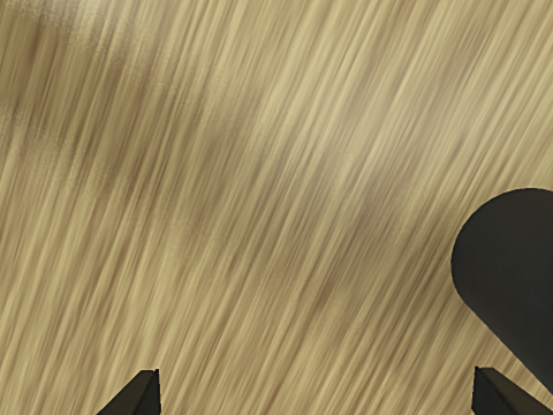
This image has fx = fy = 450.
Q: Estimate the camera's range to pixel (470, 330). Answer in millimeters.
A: 270
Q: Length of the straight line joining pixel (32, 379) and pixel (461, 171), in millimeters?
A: 274
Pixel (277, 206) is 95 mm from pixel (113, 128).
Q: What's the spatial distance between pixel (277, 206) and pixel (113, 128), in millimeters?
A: 95
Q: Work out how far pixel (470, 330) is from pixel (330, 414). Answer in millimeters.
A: 101
